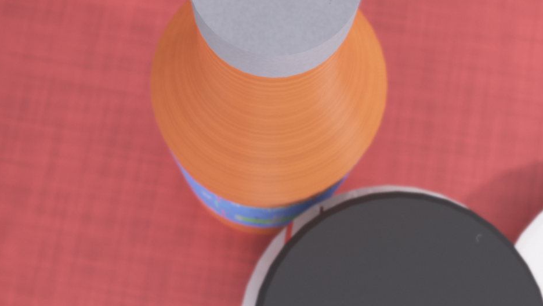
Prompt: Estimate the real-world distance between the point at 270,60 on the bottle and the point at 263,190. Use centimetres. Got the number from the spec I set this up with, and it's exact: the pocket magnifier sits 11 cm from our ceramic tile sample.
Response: 8.5 cm.

